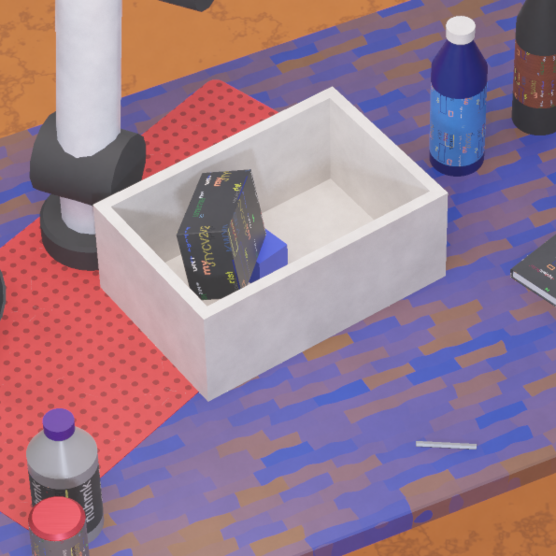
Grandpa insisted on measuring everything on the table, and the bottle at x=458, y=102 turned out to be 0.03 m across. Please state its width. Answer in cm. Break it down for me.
Actual span = 3.0 cm (as stated)
Answer: 3.0 cm
